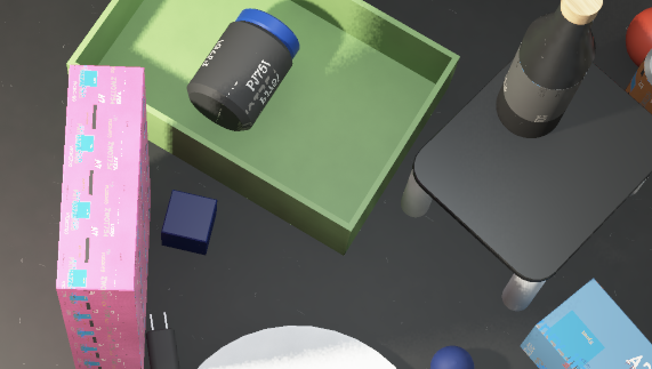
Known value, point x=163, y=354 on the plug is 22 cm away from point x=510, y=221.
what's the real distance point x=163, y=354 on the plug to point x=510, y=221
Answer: 22 cm
